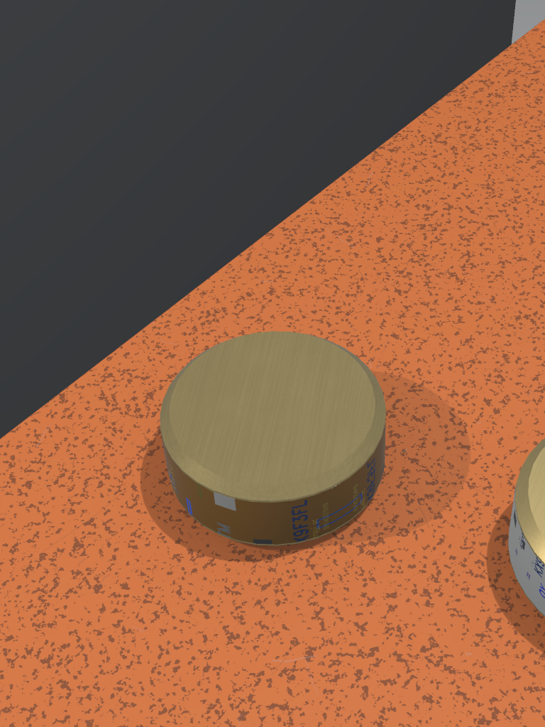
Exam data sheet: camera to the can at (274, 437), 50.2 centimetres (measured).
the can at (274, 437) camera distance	50.2 centimetres
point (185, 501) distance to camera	51.6 centimetres
